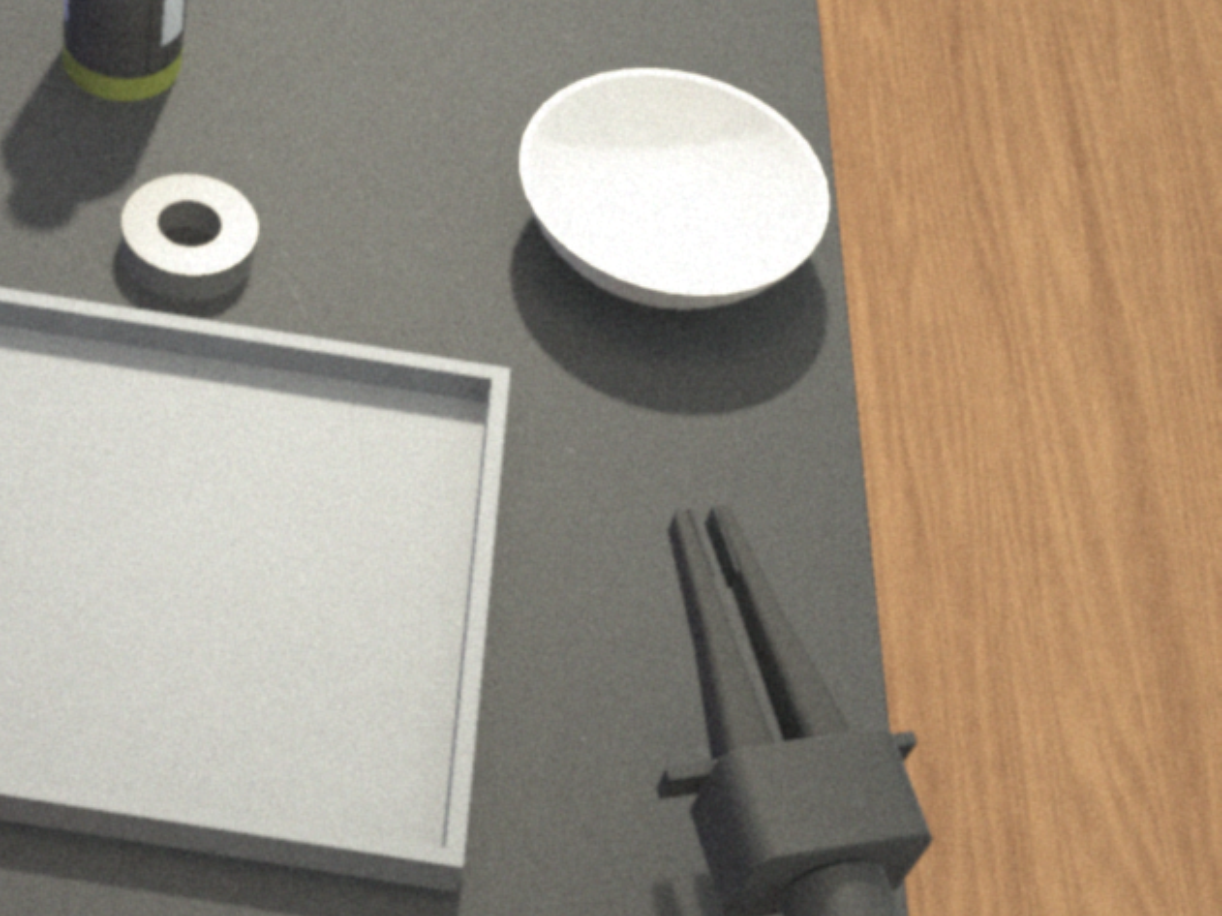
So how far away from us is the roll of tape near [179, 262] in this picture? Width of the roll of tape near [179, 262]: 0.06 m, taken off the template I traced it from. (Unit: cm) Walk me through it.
Physical size = 6.0 cm (from the question)
Opposite edges: (121, 237), (254, 237)
Size in the image = 254 - 121 = 133 px
Focal length ≈ 2510 px
Distance from the camera = focal length × physical size / size in the image = 2510 × 6.0 / 133 = 113.2 cm
